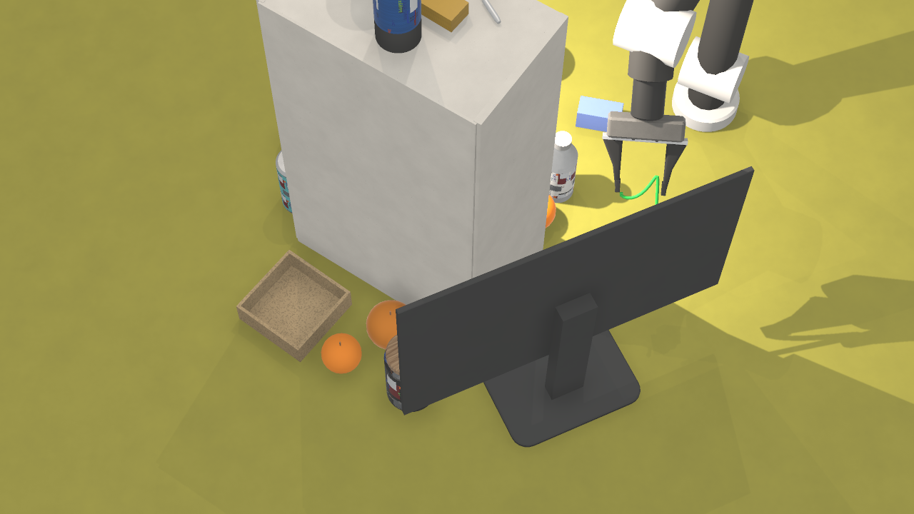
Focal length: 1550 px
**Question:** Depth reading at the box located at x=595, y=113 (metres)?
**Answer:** roughly 2.63 m

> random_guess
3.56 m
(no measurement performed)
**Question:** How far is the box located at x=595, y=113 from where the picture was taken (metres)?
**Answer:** roughly 2.63 m

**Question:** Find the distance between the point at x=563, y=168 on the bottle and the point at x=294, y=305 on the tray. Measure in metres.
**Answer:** roughly 0.49 m

